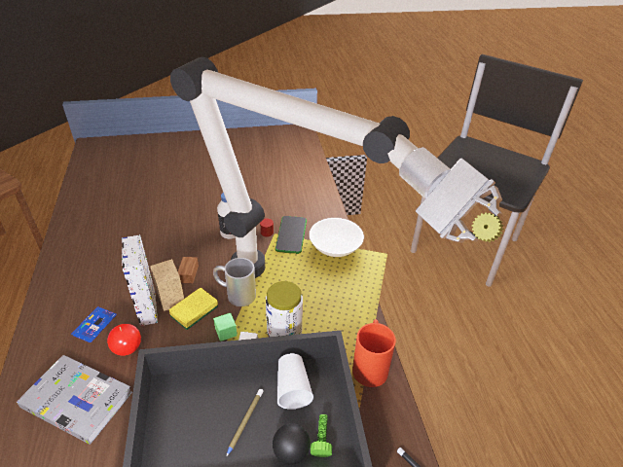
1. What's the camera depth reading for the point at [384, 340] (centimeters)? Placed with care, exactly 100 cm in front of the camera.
100 cm.
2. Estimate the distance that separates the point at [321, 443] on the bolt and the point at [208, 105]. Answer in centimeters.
65.6 cm.
